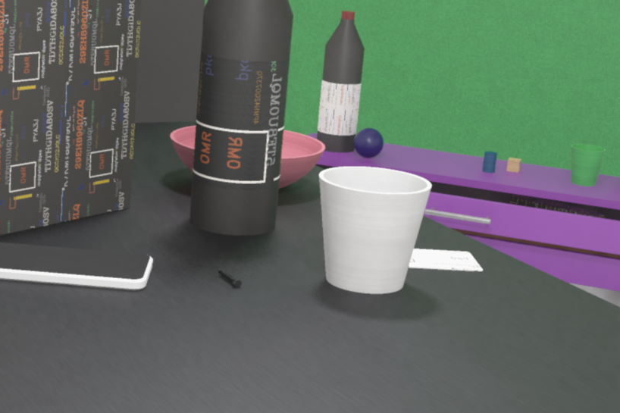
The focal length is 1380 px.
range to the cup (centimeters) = 103
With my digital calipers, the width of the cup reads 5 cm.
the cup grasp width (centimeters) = 5
